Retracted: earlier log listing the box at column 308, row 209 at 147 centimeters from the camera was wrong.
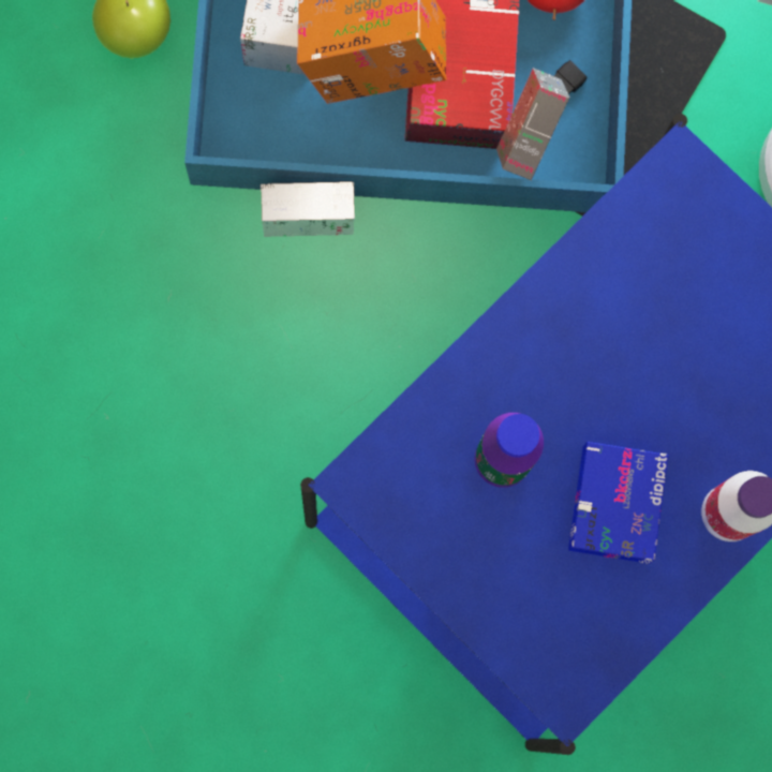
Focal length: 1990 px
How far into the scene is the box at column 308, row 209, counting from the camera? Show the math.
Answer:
Physical size ≈ 8.4 cm
Endpoints: (261, 210), (352, 208)
Size in the image = √((352 − 261)² + (210 − 208)²) = 91 px
Depth = focal length × physical size ÷ size in the image = 1990 × 8.4 ÷ 91 = 183.7 cm
